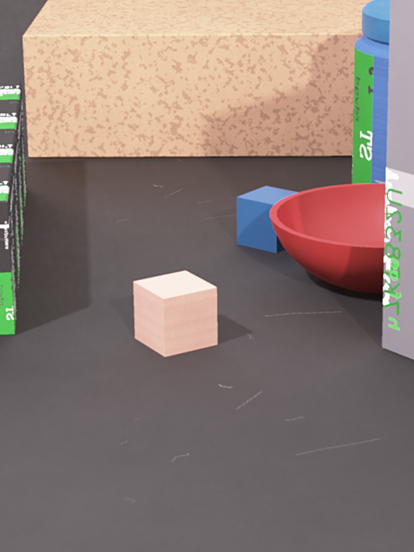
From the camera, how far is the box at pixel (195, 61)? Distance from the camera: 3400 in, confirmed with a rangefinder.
3400 in can't be right. It looks like about 37.6 in.
